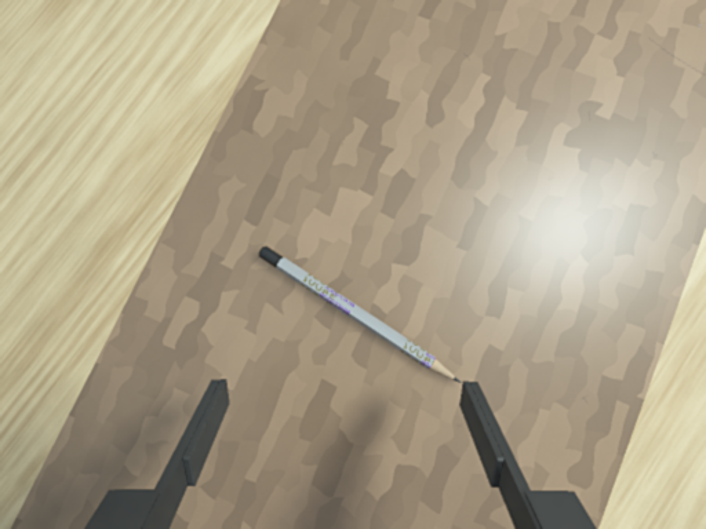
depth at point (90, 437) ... 20 centimeters
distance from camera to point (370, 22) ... 22.2 centimeters
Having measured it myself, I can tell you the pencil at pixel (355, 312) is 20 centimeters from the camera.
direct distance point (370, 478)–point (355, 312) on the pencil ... 8.6 centimeters
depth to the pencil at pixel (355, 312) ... 20 centimeters
